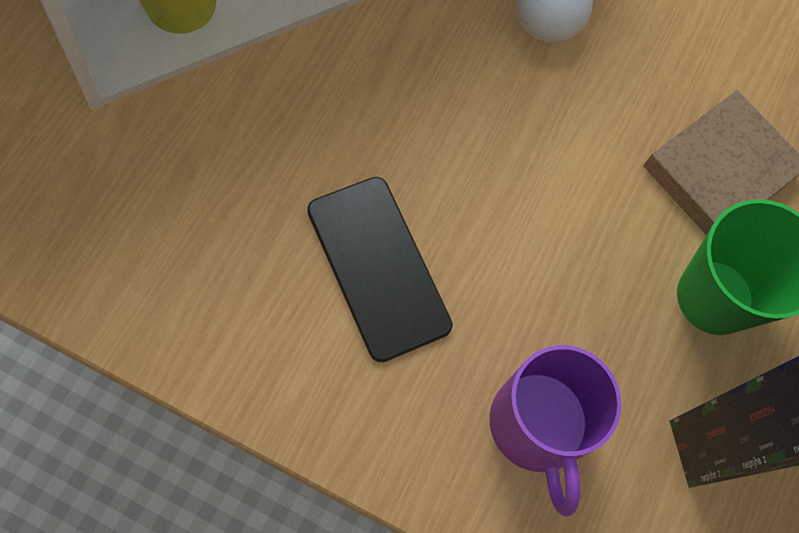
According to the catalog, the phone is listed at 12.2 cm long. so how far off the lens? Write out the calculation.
Physical span = 12.2 cm (as stated)
Edge pixels: (344, 188), (415, 348)
Span in pixels = √((415 − 344)² + (348 − 188)²) = 175 px
Focal length ≈ 1000 px
Depth = focal length × physical span ÷ span in pixels = 1000 × 12.2 ÷ 175 = 69.7 cm
